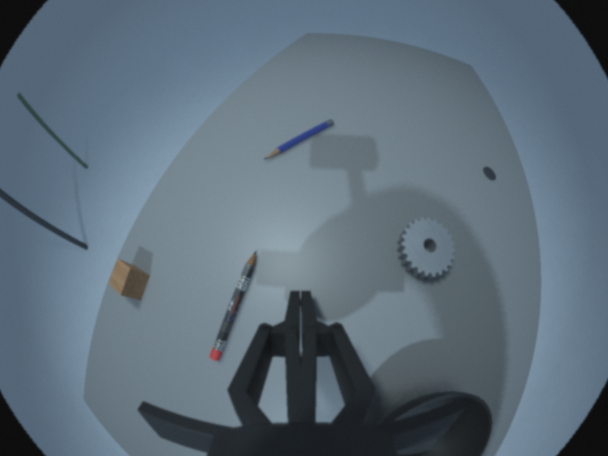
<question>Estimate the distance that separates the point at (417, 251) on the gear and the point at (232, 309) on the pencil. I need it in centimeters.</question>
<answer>16.7</answer>
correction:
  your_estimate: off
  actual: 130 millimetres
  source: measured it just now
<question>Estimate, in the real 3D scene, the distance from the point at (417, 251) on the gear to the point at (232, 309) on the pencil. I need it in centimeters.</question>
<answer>13</answer>
